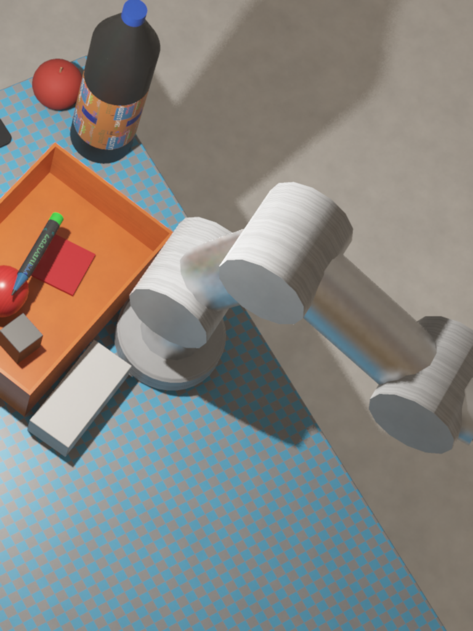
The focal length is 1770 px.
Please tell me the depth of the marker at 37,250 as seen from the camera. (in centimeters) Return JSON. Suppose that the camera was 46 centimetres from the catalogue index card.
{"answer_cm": 227}
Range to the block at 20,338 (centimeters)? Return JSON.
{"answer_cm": 225}
